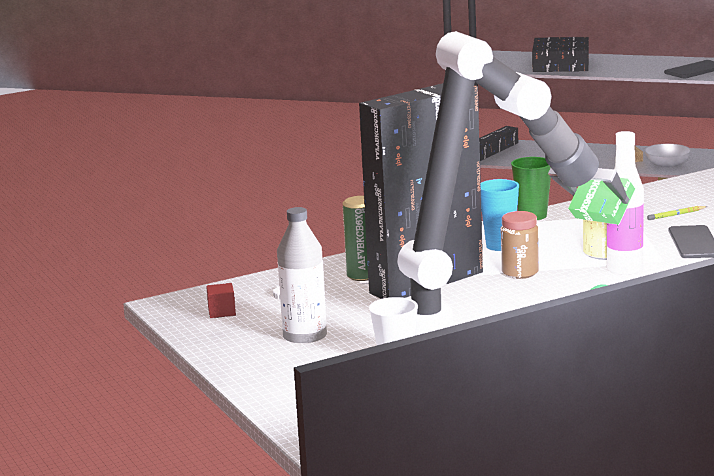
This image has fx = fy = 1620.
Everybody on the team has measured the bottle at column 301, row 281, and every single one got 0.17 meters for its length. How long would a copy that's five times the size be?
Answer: 0.85 meters
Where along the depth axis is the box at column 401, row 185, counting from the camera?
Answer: Approximately 2.06 meters
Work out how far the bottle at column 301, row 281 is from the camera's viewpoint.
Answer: Approximately 1.96 meters
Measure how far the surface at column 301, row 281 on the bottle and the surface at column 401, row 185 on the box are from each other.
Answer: Approximately 0.2 meters
